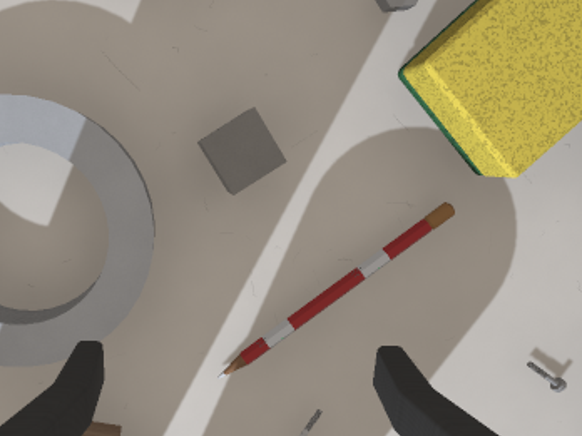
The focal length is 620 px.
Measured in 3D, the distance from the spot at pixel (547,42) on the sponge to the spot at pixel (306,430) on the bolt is 0.2 meters.
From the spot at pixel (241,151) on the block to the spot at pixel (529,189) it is 0.144 meters.
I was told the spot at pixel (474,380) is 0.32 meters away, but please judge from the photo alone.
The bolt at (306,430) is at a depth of 0.297 meters.
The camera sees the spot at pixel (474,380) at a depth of 0.316 meters.
